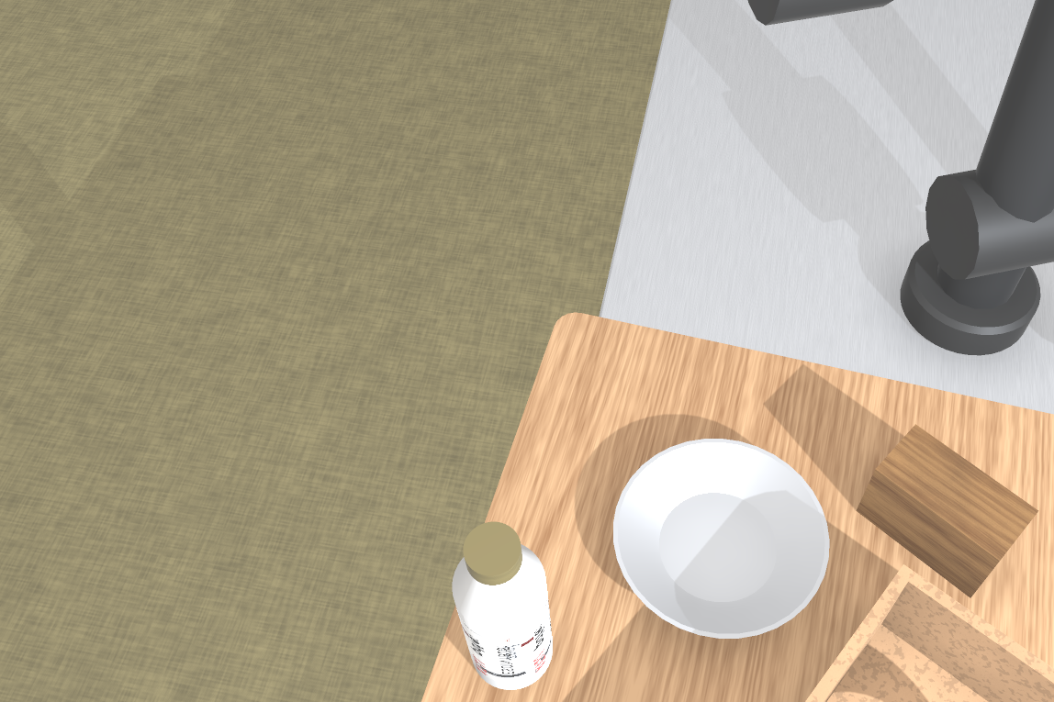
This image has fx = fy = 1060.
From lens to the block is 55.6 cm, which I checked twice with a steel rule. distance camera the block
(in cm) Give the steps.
Depth ≈ 55.6 cm (your figure)
Answer: 55.6 cm
